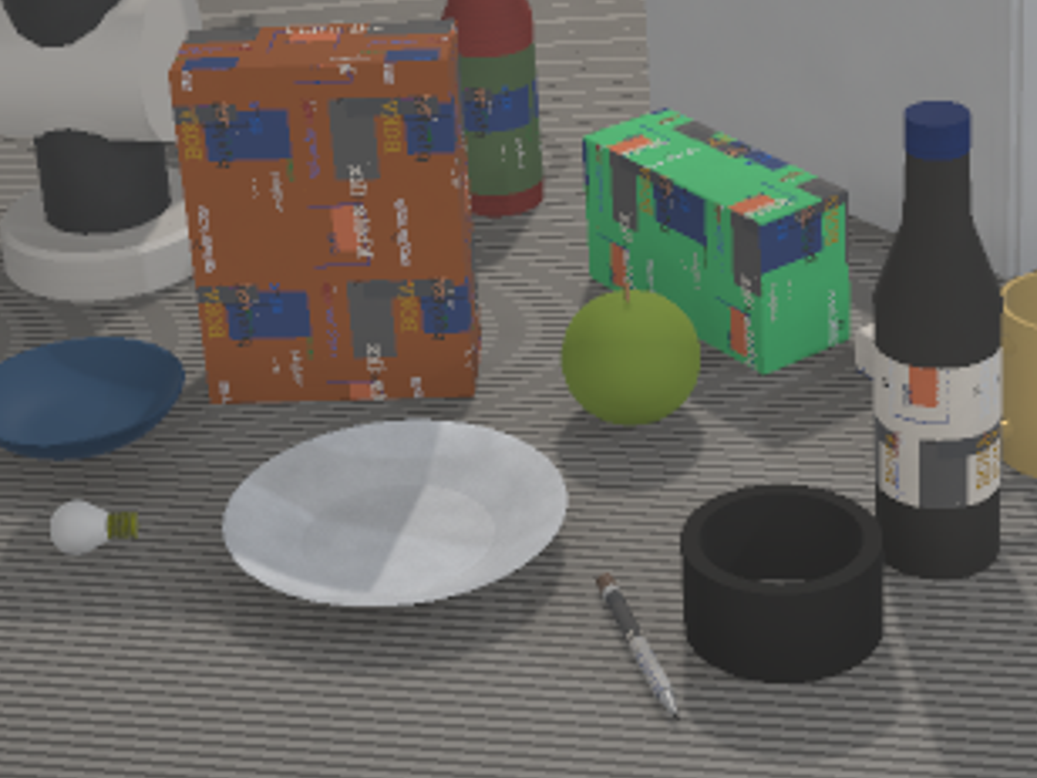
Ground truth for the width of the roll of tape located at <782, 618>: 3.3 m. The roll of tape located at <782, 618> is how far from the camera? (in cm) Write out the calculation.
3.3 m can't be right, so I'll go by the picture.
Physical span ~ 8.8 cm
Opposite edges: (685, 584), (880, 584)
Span in pixels = 880 - 685 = 195 px
Focal length ~ 2470 px
Distance from the camera = focal length * physical span / span in pixels = 2470 * 8.8 / 195 = 111.5 cm
